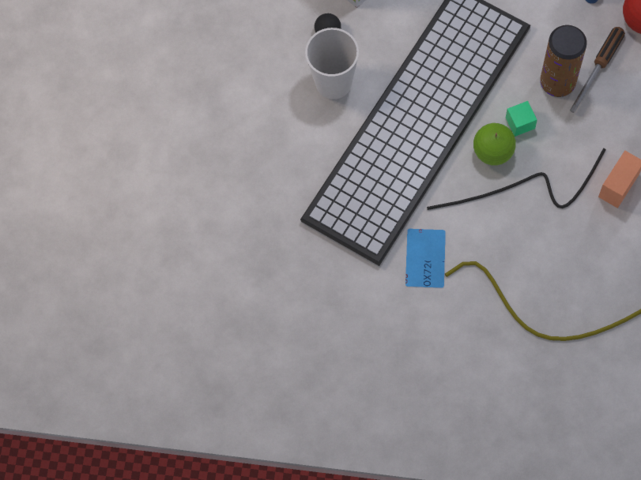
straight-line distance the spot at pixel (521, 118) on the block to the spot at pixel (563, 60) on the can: 0.12 meters
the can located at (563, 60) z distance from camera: 2.25 meters
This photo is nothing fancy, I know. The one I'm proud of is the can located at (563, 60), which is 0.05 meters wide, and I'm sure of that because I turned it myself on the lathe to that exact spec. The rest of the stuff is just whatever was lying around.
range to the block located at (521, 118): 2.2 meters
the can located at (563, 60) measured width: 0.05 meters
